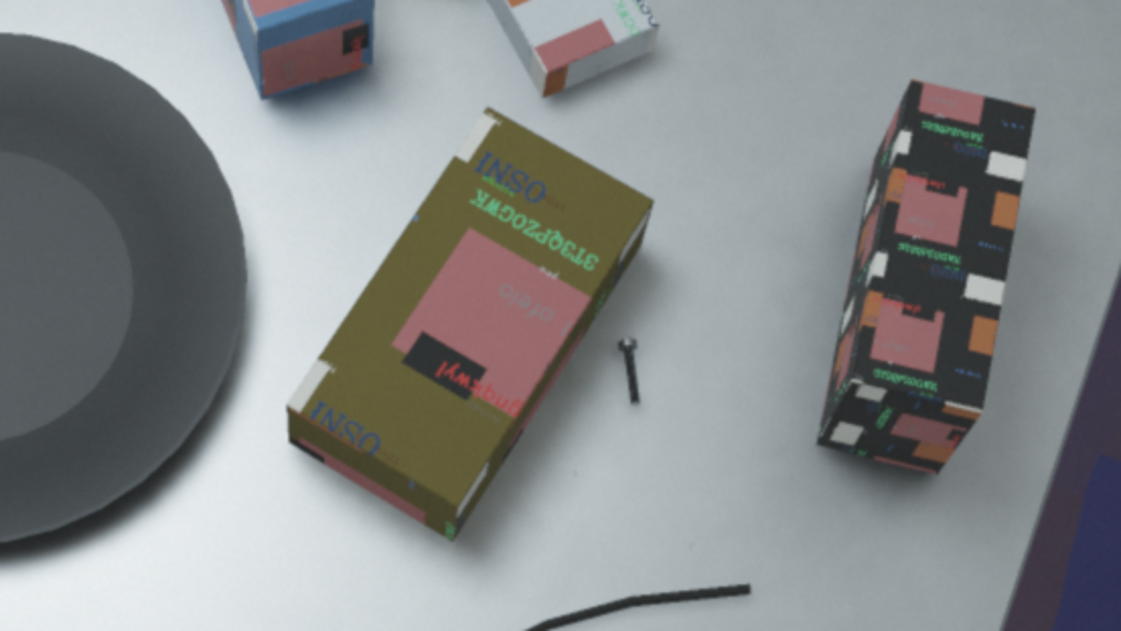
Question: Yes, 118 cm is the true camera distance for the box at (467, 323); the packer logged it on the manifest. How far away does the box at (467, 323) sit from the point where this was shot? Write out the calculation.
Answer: Distance = 118.0 cm (from the question)
No estimate is needed, so the answer is 118.0 cm.
